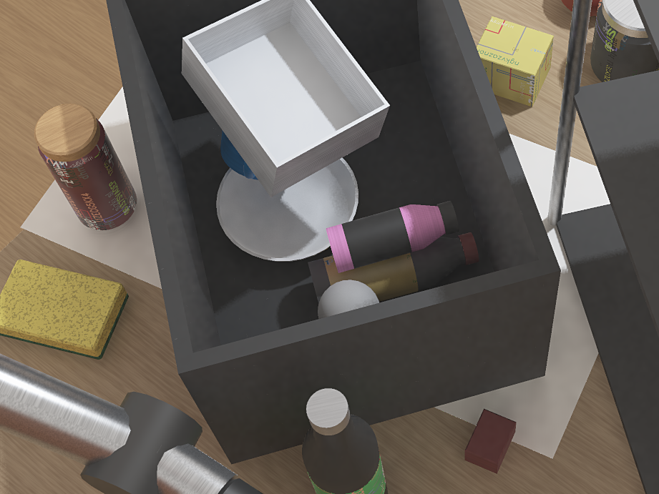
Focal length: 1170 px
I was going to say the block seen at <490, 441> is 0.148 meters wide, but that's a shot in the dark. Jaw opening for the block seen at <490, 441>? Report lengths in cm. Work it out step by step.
Depth ≈ 103.8 cm
Endpoints: (473, 433), (507, 448)
Size in pixels = √((507 − 473)² + (448 − 433)²) = 37 px
Physical size = depth × size in pixels ÷ focal length = 103.8 × 37 ÷ 1170 = 3.3 cm
